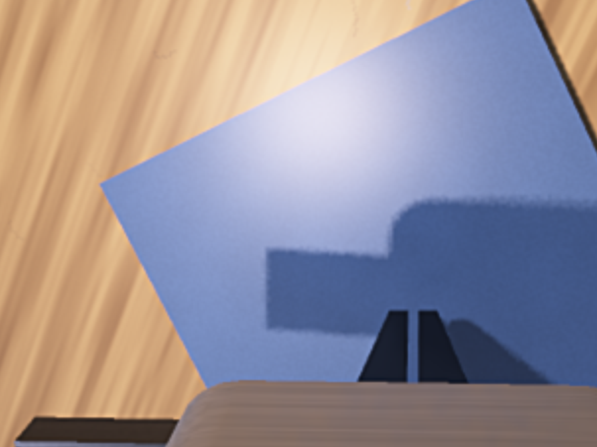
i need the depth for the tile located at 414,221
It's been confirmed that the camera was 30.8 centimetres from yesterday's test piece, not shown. About 14.4 centimetres.
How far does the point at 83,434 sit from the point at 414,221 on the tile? About 7.3 centimetres.
